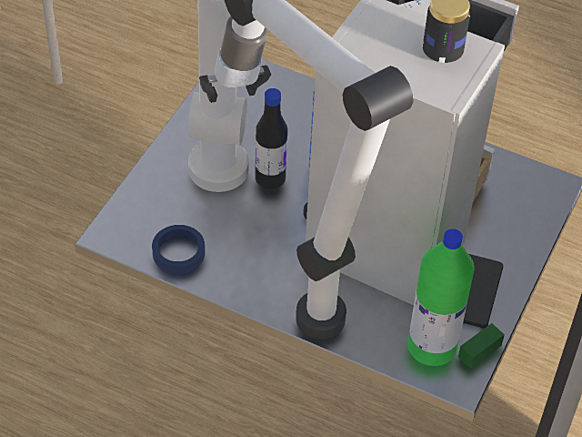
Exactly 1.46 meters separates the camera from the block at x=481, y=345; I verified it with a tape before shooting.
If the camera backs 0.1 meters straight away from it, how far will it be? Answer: 1.56 meters
